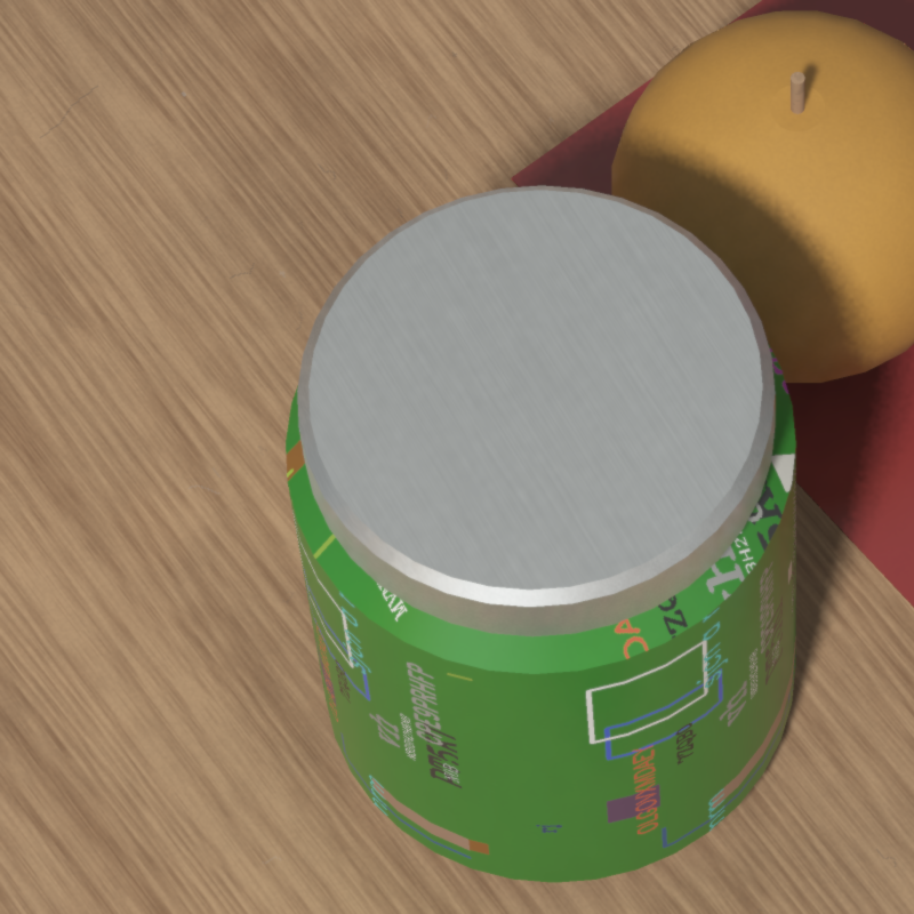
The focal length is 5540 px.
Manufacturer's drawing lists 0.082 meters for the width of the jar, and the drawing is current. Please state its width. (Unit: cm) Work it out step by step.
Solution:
Actual size = 8.2 cm (your figure)
No estimate is needed, so the answer is 8.2 cm.
